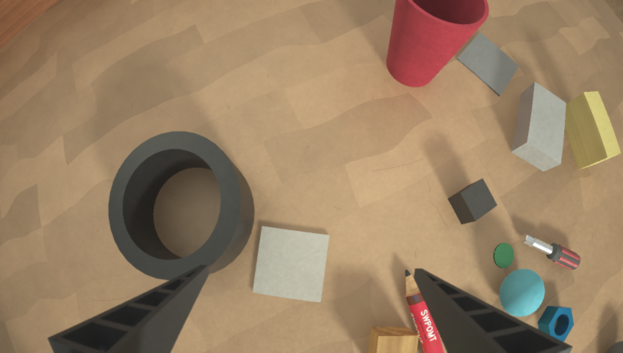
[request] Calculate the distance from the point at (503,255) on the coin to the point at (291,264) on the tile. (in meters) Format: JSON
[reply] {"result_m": 0.18}
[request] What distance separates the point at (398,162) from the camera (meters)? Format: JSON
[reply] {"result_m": 0.249}
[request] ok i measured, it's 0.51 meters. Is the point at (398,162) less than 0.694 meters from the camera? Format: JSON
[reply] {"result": true}
